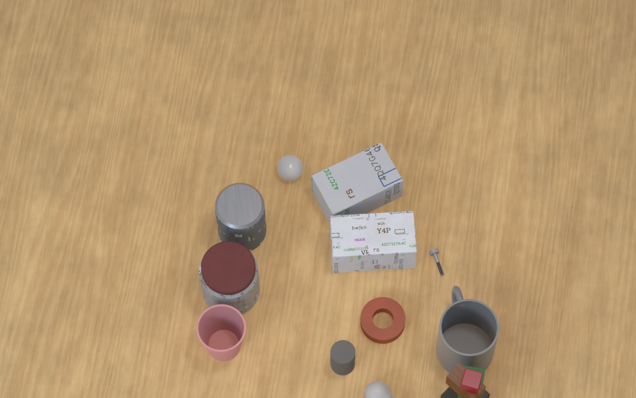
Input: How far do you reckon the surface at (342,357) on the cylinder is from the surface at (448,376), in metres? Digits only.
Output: 0.17
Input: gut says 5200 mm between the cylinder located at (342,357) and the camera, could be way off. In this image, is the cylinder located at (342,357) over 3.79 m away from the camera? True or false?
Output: False.
